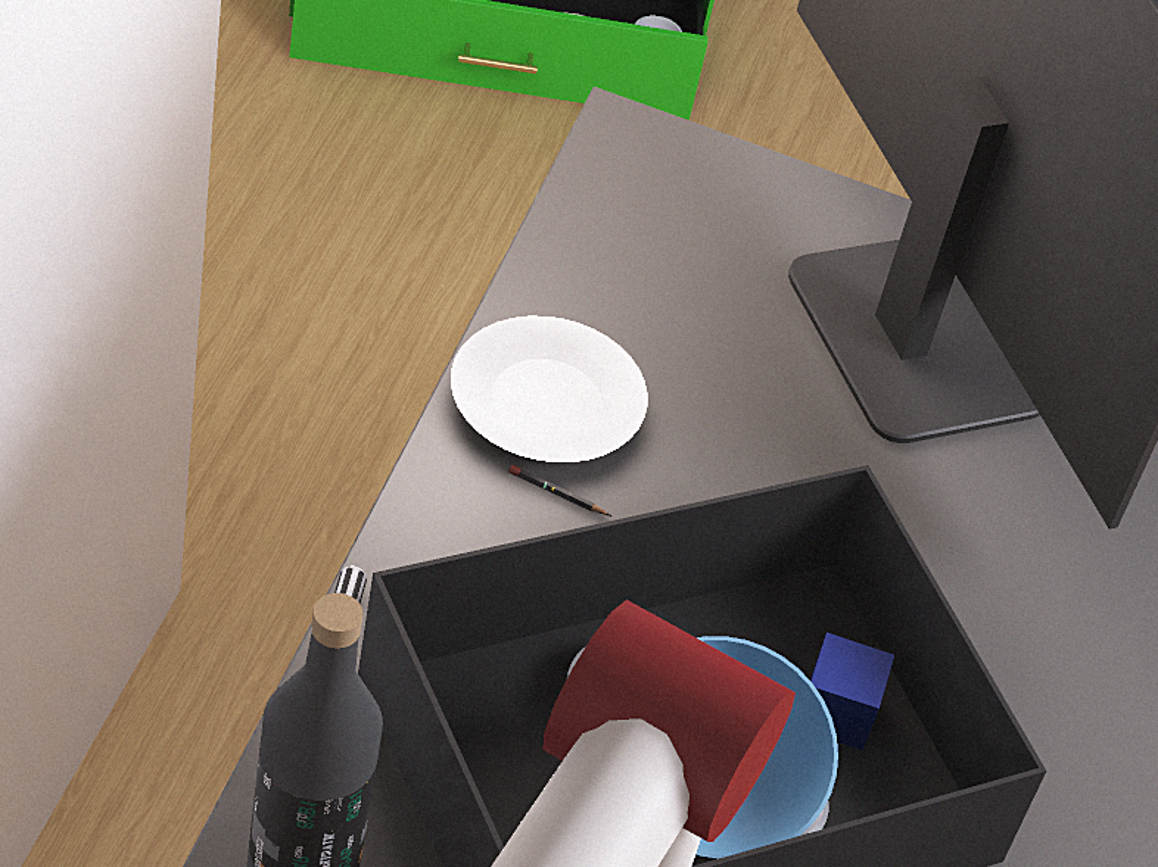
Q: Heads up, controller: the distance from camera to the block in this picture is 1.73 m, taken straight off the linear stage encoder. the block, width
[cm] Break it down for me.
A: Depth ≈ 173.0 cm (given)
Edge pixels: (810, 679), (880, 703)
Span in the image = √((880 - 810)² + (703 - 679)²) = 74 px
Focal length ≈ 2800 px
Actual span = depth · span in the image / focal length = 173.0 · 74 / 2800 = 4.6 cm
